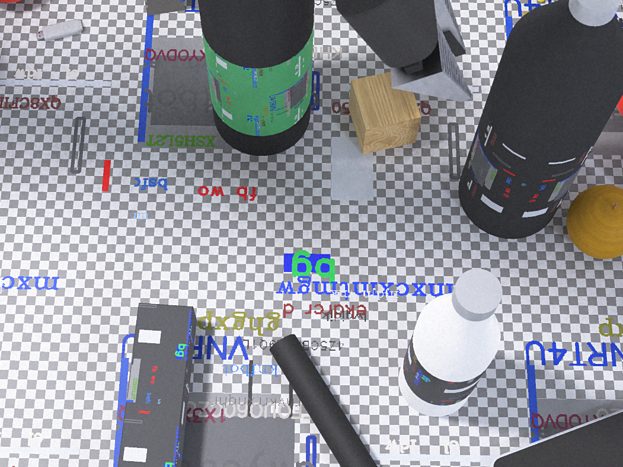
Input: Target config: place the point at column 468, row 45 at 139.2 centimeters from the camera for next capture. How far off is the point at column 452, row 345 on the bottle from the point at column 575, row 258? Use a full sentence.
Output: Taking depth into account, the point at column 452, row 345 on the bottle and the point at column 575, row 258 are 24.8 centimeters apart.
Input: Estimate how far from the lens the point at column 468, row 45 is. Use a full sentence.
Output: Along the camera's viewing axis, the point at column 468, row 45 is 104.8 centimeters out.
